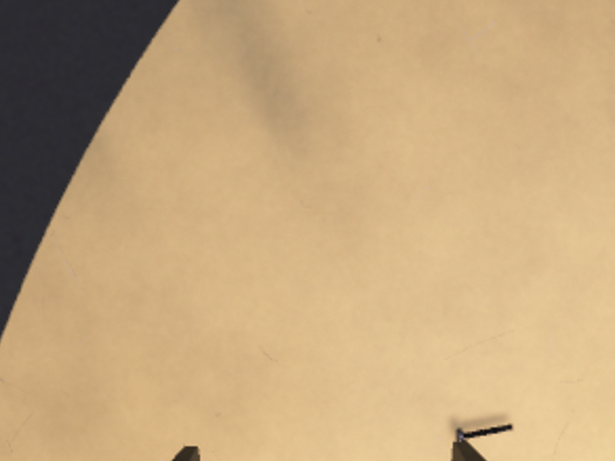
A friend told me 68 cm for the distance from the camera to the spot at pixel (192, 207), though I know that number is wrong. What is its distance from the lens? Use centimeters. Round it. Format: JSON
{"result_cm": 26}
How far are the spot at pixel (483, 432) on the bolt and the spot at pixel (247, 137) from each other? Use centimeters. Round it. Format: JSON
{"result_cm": 20}
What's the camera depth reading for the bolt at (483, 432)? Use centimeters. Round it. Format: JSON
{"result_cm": 26}
